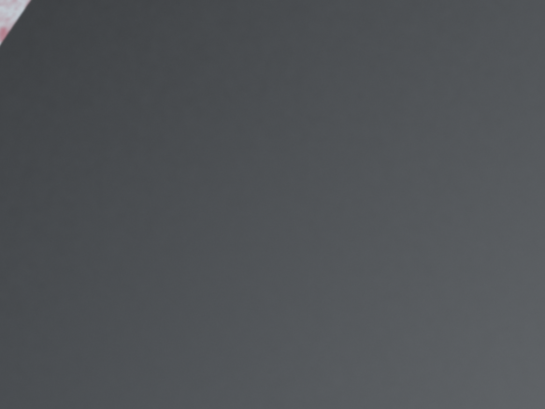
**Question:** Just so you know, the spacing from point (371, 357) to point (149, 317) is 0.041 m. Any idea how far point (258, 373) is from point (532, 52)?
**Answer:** 0.076 m.

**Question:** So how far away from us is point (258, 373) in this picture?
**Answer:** 0.249 m.

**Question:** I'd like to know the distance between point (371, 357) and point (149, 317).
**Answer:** 0.041 m.

